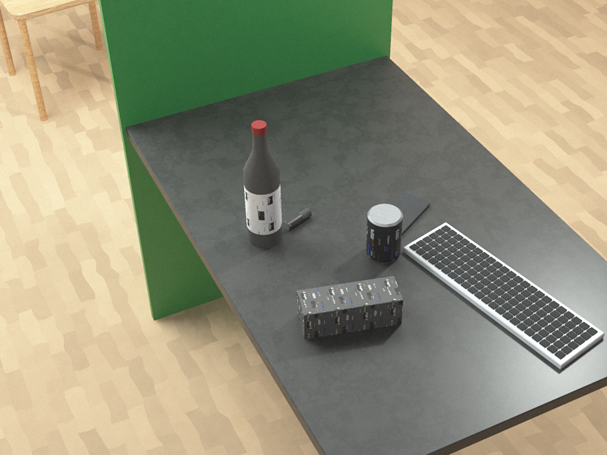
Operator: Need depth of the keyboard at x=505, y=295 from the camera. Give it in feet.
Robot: Maybe 6.5 feet.
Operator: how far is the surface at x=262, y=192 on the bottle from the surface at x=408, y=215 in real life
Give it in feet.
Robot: roughly 1.2 feet
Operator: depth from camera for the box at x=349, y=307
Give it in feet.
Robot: The depth is 6.2 feet.
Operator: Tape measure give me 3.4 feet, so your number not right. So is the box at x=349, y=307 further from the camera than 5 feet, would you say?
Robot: No.
